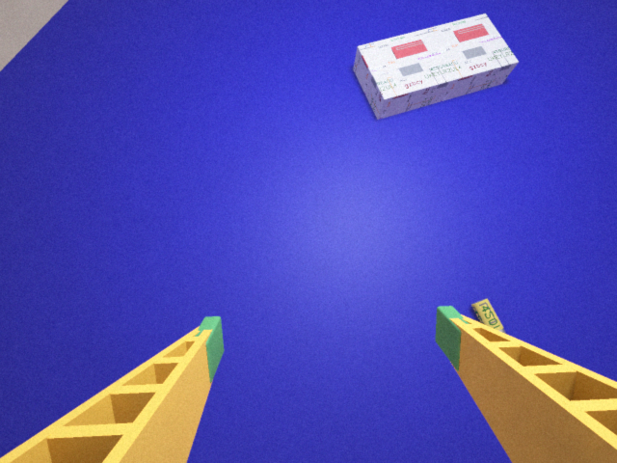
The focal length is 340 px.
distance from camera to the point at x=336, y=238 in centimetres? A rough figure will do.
41 cm
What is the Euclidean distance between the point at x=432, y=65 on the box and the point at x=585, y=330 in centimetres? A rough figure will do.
37 cm
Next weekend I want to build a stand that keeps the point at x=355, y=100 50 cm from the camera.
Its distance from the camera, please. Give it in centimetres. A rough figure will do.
48 cm
